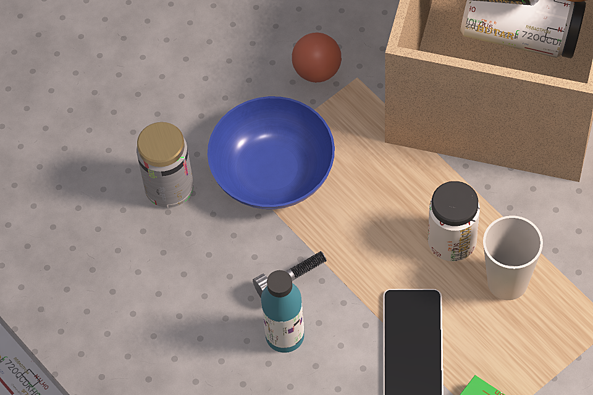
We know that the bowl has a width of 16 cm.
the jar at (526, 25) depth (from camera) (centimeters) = 247
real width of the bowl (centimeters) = 16
